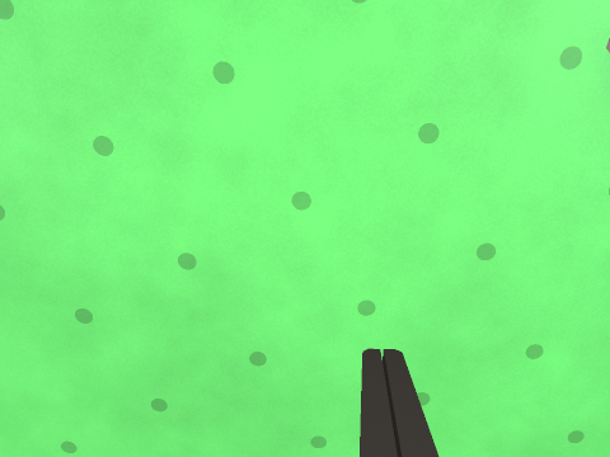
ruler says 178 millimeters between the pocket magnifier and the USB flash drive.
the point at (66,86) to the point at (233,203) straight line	68 millimeters
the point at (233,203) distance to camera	185 millimeters
